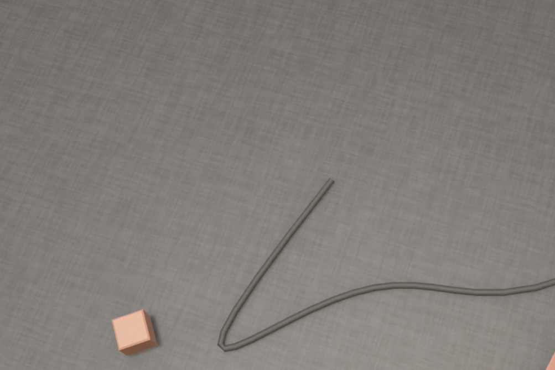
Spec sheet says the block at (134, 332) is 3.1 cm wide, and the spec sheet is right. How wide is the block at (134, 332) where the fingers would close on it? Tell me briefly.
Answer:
3.1 cm
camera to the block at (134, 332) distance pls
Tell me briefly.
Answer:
That's 77.9 cm.
